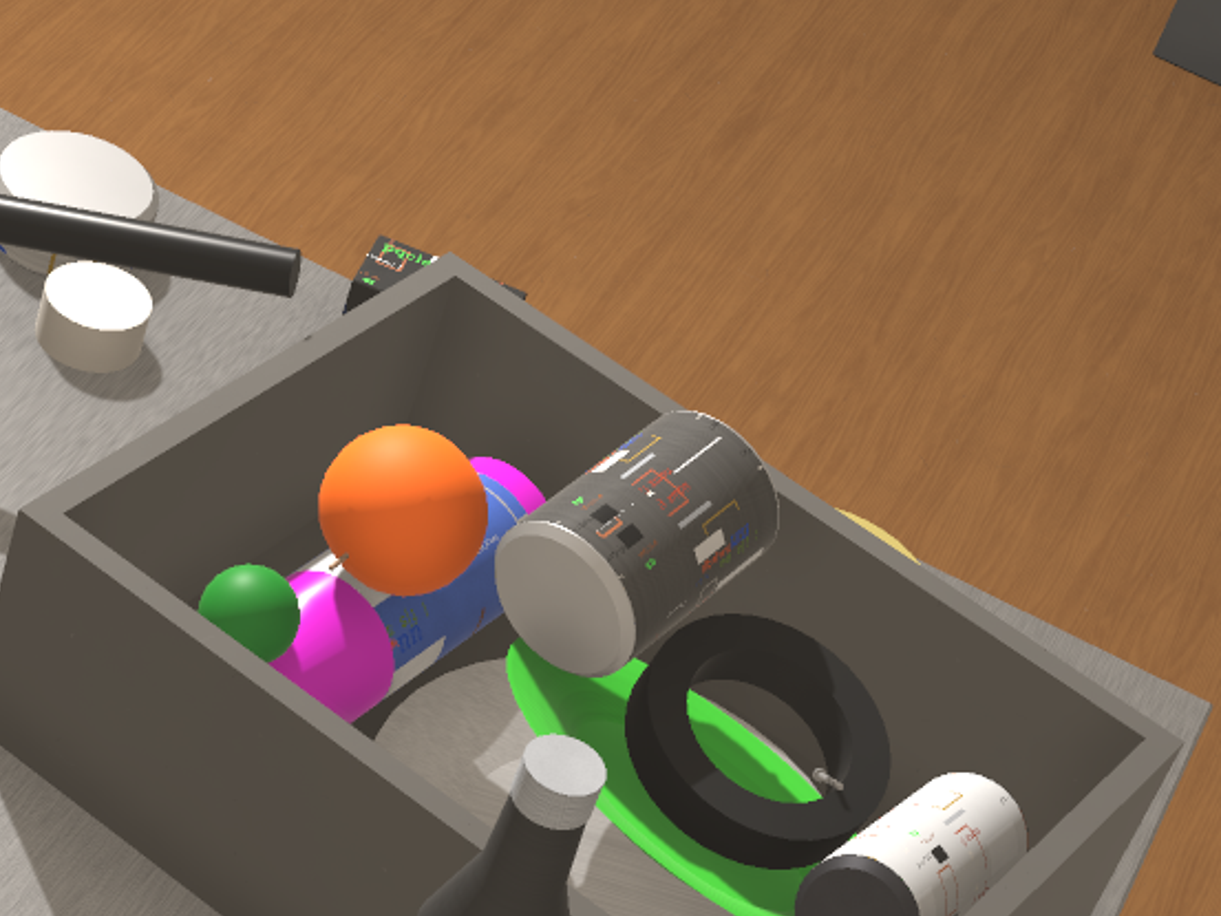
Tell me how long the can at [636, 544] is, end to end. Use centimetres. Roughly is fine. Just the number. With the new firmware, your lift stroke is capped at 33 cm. 13
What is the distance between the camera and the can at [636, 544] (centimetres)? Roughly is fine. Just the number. 153
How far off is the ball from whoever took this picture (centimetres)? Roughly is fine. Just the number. 153
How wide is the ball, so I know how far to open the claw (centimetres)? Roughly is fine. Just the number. 4
